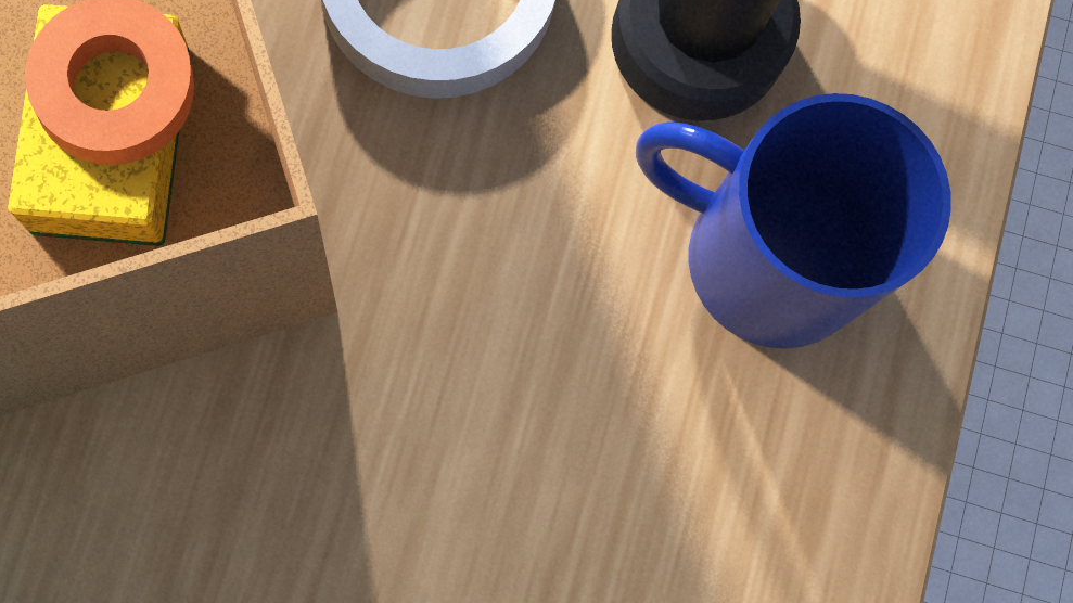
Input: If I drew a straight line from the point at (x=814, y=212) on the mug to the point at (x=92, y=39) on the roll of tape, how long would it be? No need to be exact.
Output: 31 cm
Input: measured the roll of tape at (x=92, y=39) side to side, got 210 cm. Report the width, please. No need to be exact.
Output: That 210 cm doesn't fit this picture. I'd estimate 6 cm.
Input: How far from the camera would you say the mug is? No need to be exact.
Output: 70 cm
